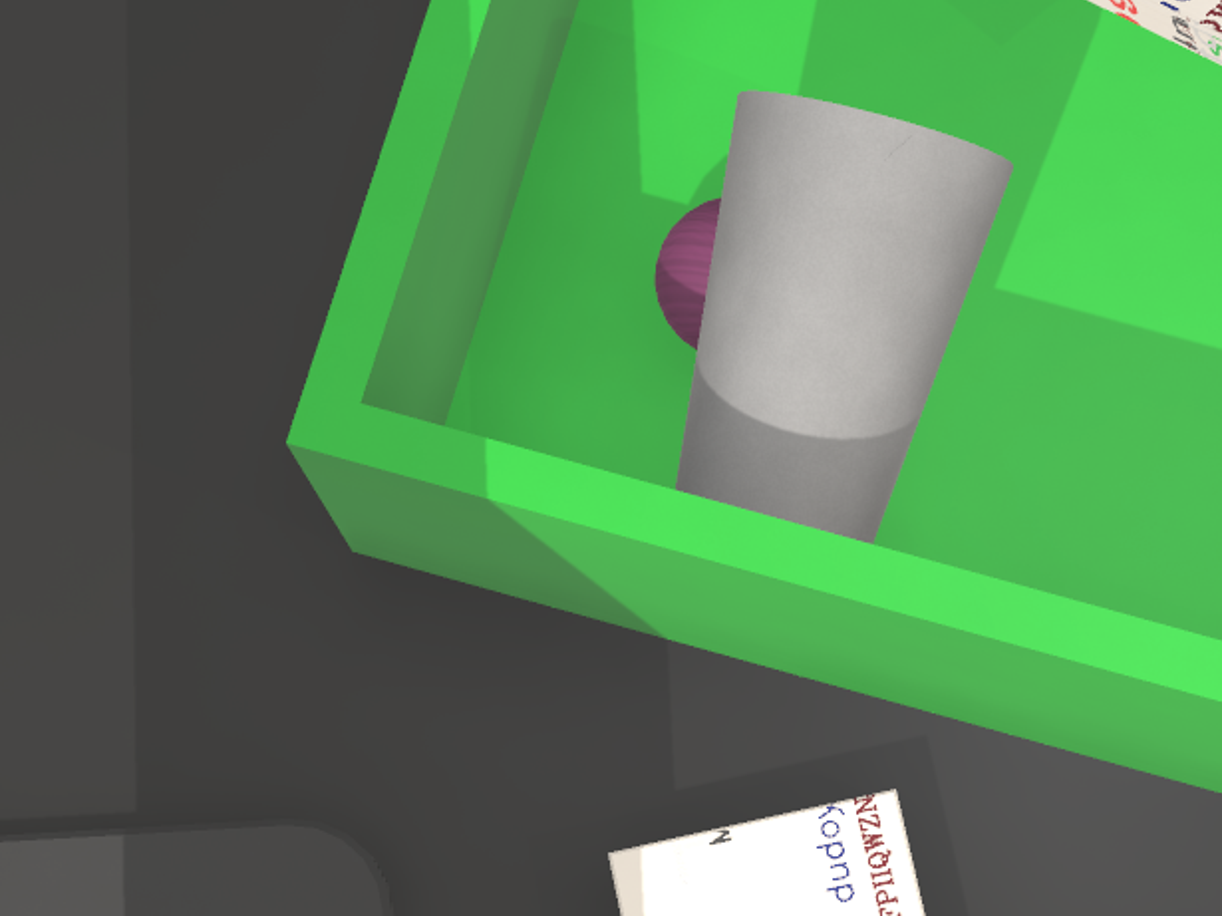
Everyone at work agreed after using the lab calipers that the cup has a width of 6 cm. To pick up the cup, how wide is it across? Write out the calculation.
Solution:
True size ≈ 6.0 cm (your figure)
So the width is 6.0 cm.
